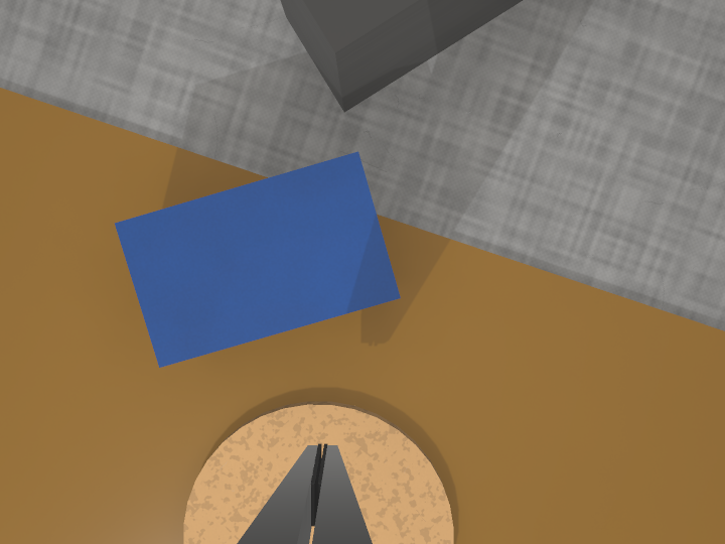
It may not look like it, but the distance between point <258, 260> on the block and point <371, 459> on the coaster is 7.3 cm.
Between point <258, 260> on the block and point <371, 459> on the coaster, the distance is 7.3 cm.
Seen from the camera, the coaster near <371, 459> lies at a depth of 16.2 cm.
